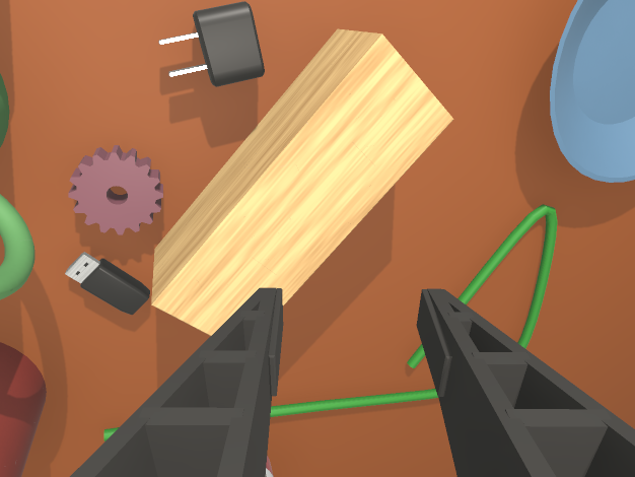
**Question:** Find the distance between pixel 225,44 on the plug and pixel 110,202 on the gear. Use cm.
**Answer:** 8.8 cm.

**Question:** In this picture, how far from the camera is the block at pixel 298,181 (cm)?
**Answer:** 18.5 cm.

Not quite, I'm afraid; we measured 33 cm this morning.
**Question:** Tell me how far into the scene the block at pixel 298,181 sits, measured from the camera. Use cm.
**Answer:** 33 cm.

